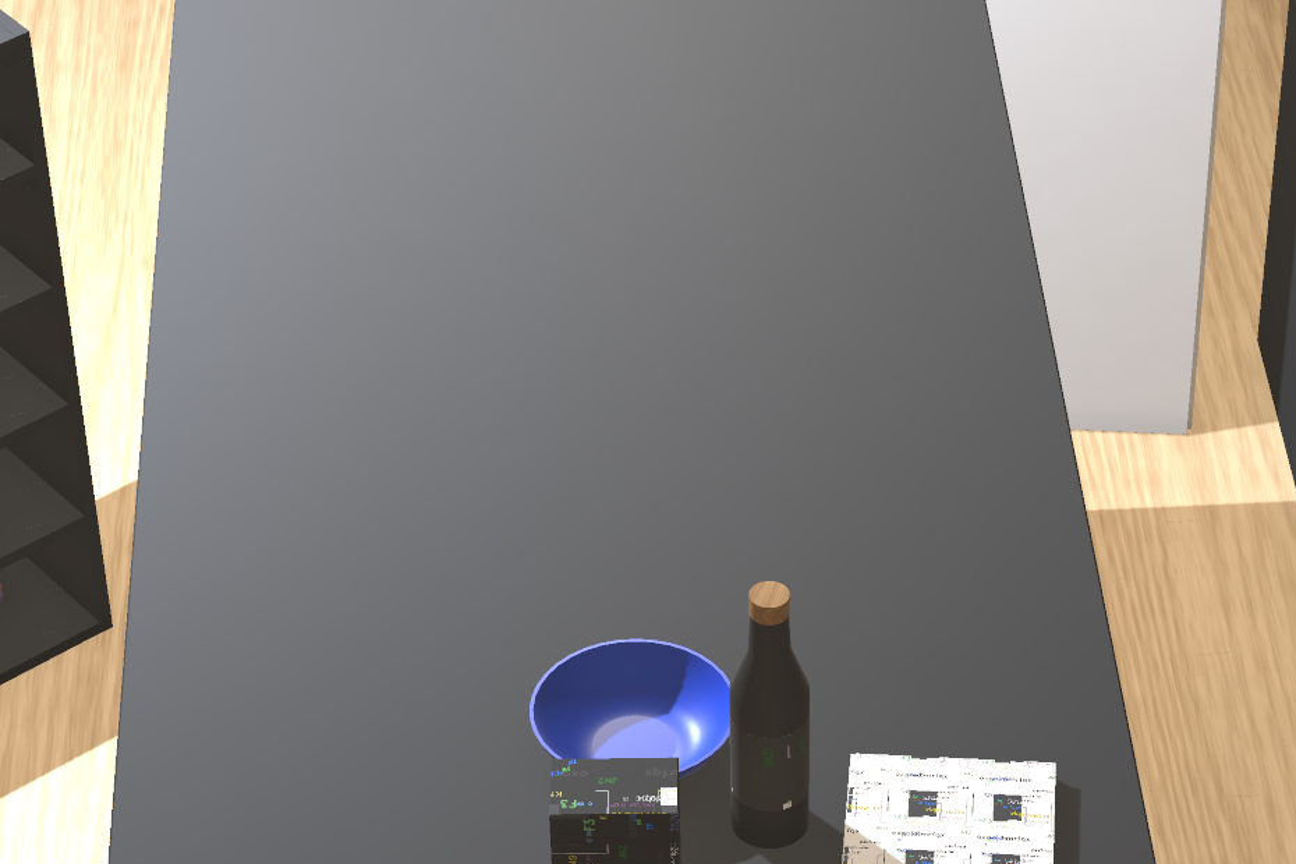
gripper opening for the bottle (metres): 0.06
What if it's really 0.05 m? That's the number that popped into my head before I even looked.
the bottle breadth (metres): 0.06
